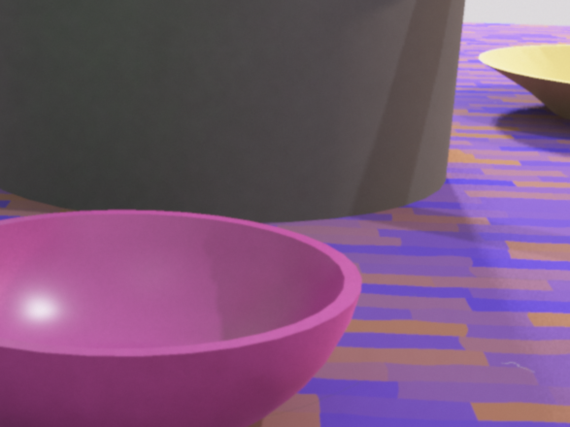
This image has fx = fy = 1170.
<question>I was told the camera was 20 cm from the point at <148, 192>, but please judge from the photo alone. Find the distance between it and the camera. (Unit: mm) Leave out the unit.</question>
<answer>340</answer>
